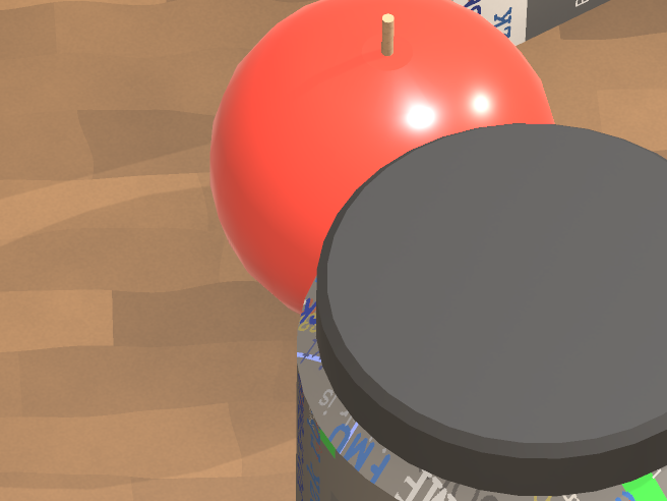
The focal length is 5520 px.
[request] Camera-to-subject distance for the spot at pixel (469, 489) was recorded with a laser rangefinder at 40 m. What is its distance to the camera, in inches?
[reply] It looks closer to 40 in, so I'd double-check that 40 m.
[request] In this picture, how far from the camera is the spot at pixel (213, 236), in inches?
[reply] 47.4 in
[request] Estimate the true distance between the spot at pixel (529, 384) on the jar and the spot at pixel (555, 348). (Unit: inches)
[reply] 0.4 in
